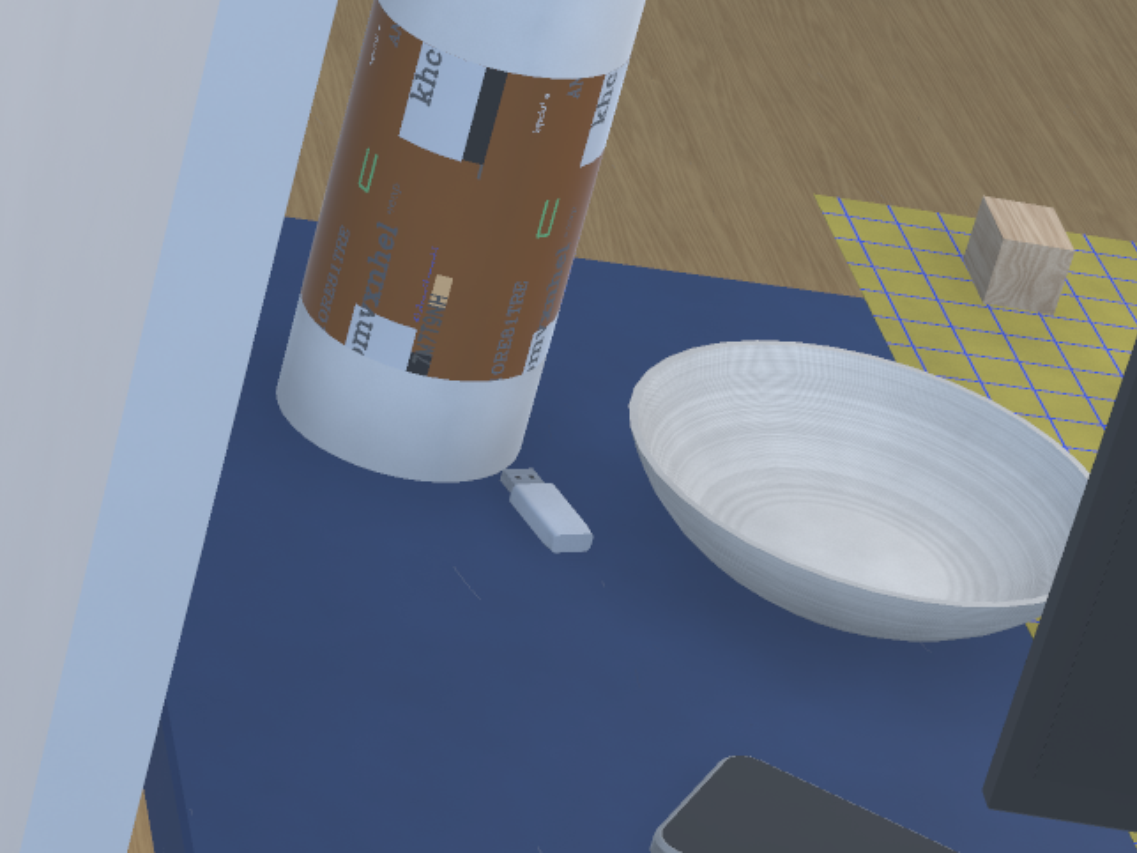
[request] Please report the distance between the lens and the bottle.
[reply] Approximately 1.42 meters
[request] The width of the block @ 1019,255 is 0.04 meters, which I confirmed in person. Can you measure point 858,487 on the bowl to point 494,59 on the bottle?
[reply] Approximately 0.22 meters
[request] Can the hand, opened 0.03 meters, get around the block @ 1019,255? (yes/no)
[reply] No
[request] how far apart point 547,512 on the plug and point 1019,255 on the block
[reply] Approximately 0.3 meters
